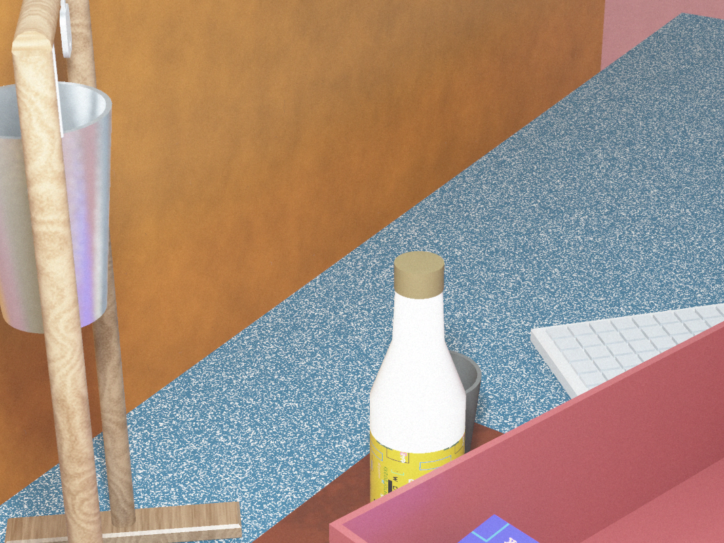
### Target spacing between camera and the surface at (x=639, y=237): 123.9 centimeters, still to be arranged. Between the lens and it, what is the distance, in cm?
The surface at (x=639, y=237) sits about 148.5 cm away.

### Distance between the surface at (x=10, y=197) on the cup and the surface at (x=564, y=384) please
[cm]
It comes to 59.3 cm.

